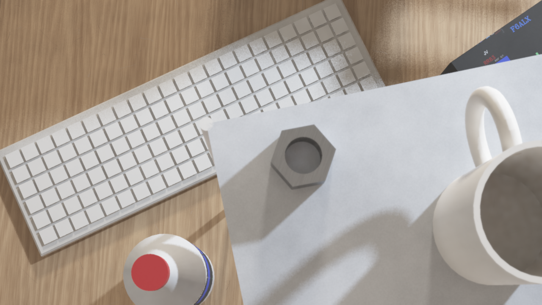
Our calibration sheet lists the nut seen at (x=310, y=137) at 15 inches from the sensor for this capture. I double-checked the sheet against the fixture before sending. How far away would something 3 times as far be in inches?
It works out to 45 inches.
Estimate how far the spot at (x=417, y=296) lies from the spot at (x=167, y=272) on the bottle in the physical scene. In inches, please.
I get 8.3 inches.
